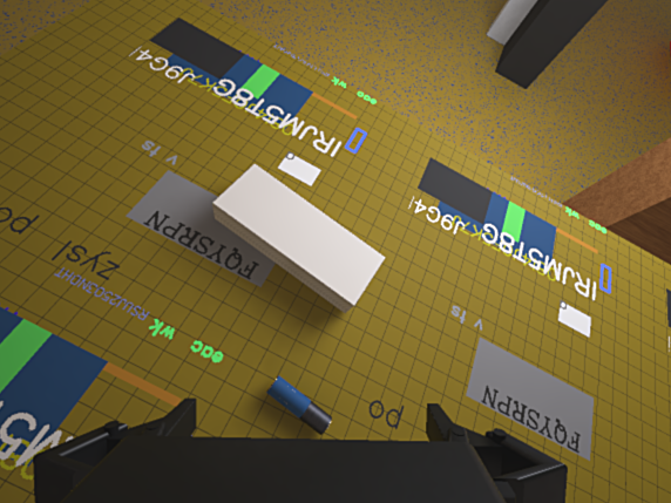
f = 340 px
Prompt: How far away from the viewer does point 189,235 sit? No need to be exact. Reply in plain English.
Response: Point 189,235 has a depth from the camera of 11 inches.

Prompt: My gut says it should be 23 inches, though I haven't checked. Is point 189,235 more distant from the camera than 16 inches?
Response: no

